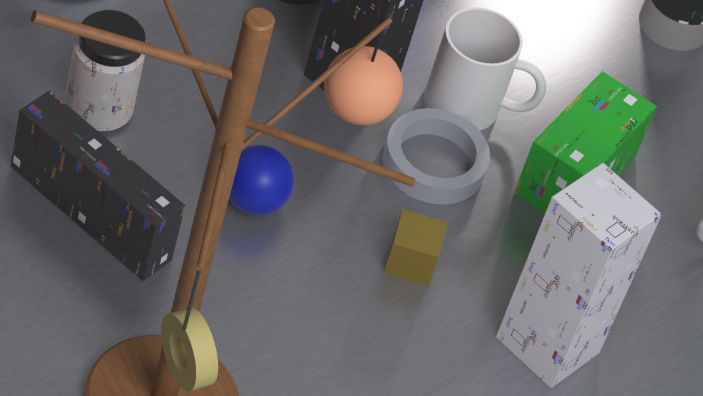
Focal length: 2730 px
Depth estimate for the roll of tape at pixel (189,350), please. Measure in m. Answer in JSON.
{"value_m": 2.13}
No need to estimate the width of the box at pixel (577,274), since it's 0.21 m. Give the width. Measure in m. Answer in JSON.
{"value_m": 0.21}
